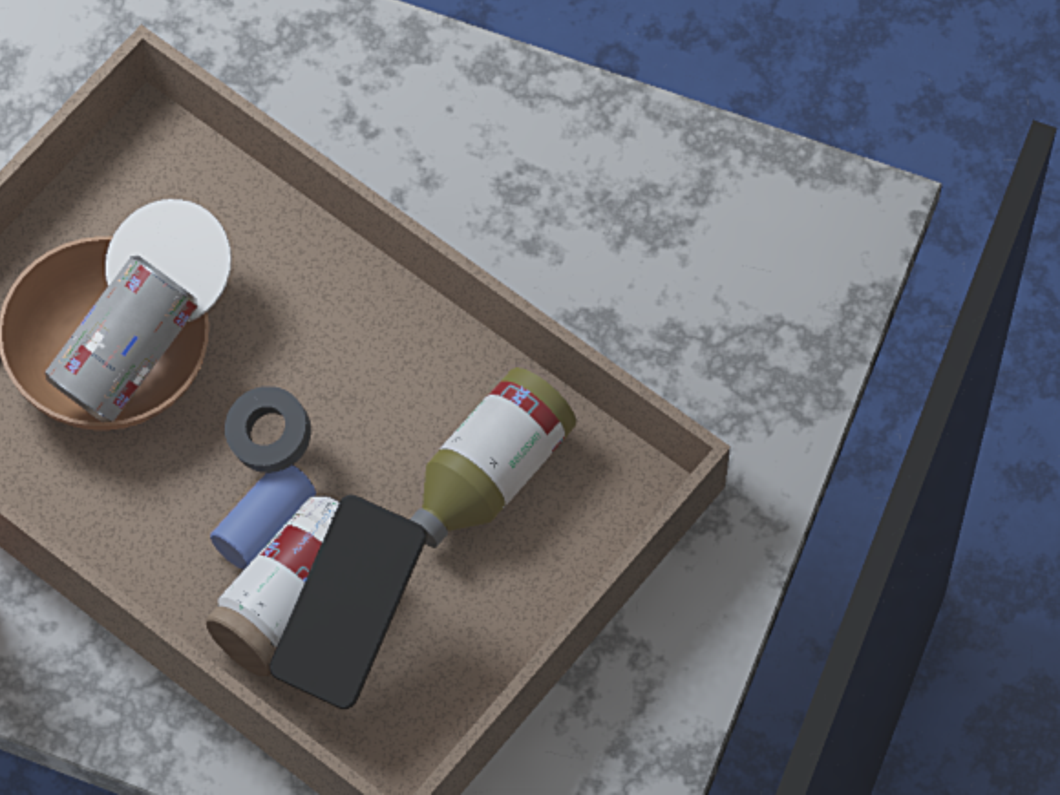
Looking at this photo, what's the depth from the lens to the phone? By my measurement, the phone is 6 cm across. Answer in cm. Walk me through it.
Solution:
Physical size ≈ 6.0 cm, as given
Edge pixels: (304, 583), (391, 620)
Apparent size = √((391 − 304)² + (620 − 583)²) = 95 px
Focal length ≈ 4850 px
Depth = focal length × physical size / apparent size = 4850 × 6.0 / 95 = 306.3 cm
